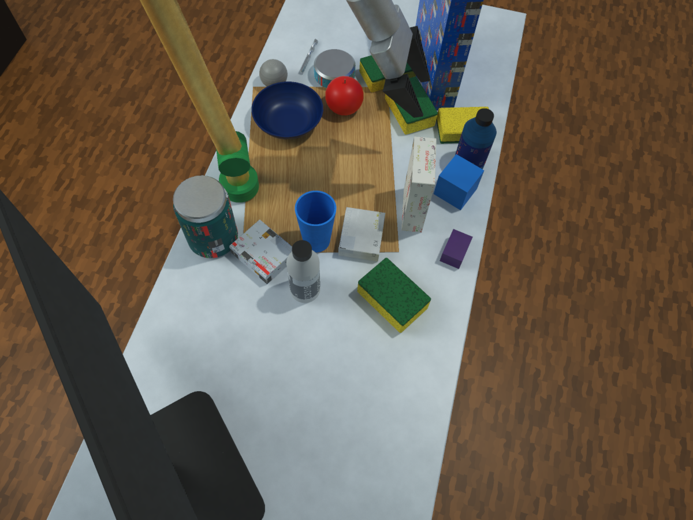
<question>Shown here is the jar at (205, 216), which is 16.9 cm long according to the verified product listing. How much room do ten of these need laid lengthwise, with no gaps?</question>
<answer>It works out to 169 cm.</answer>
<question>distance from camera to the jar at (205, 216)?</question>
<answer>It's 106.8 cm away.</answer>
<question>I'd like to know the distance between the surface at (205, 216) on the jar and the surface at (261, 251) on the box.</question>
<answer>14.9 cm</answer>
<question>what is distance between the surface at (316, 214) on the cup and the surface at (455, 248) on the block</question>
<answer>It comes to 28.4 cm.</answer>
